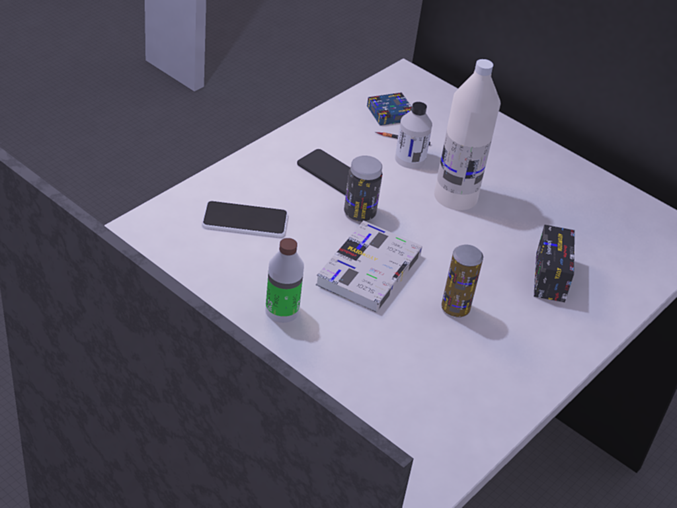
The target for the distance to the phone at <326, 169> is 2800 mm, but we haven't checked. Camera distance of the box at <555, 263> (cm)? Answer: roughly 205 centimetres
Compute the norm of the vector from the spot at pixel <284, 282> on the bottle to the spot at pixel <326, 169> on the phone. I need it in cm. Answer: roughly 44 centimetres
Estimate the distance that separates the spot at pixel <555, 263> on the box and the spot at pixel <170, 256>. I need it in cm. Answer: roughly 69 centimetres
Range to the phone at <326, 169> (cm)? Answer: roughly 229 centimetres
